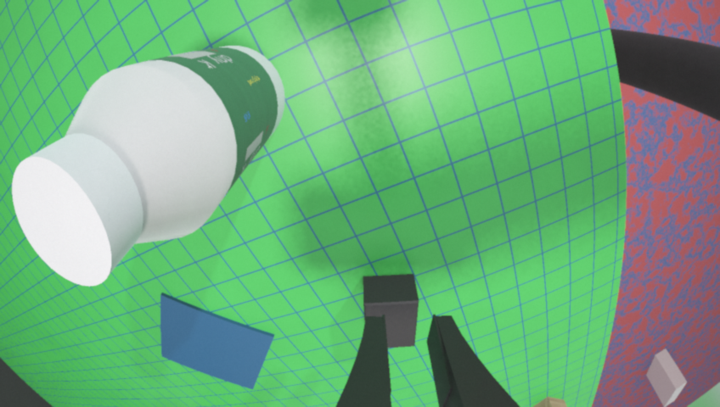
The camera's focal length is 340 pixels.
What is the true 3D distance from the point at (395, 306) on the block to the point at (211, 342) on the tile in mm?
151
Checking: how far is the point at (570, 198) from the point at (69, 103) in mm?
302
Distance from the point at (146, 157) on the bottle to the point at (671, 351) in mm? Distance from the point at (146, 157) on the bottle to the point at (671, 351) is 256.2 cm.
2562
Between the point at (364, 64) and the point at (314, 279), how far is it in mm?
120
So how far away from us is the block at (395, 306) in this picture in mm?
170
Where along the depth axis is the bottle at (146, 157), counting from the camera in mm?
59
